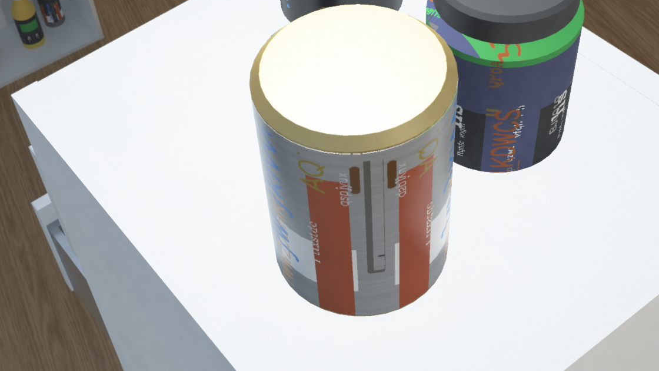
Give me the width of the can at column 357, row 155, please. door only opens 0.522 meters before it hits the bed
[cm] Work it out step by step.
Depth ≈ 36.7 cm
Endpoints: (260, 160), (452, 160)
Size in the image = 452 - 260 = 192 px
Focal length ≈ 1000 px
Actual size = depth · size in the image / focal length = 36.7 · 192 / 1000 = 7.0 cm
